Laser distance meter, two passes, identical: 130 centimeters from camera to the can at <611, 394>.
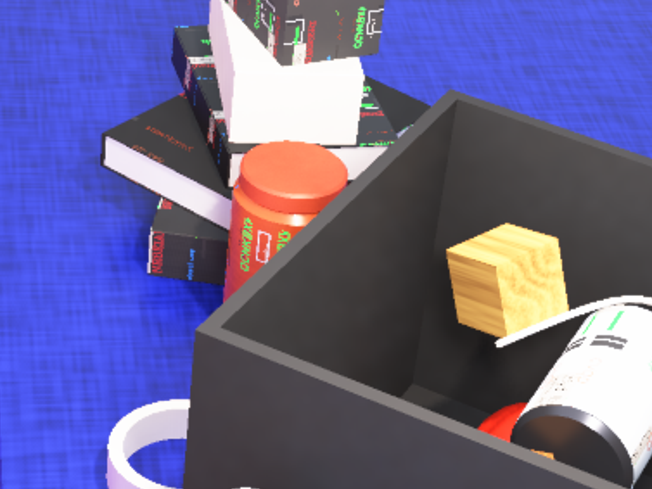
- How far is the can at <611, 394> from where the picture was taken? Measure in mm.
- 1300 mm
